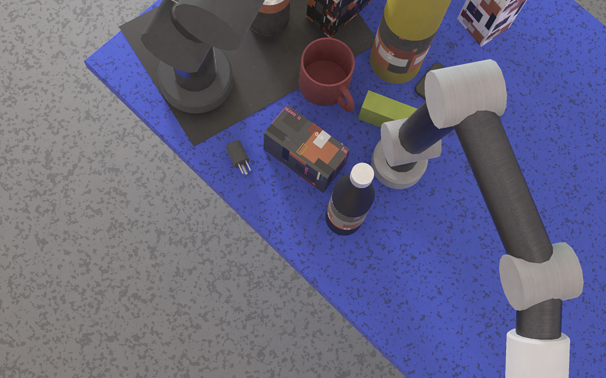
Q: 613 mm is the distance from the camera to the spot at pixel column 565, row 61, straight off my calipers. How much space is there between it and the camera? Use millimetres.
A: 613 mm
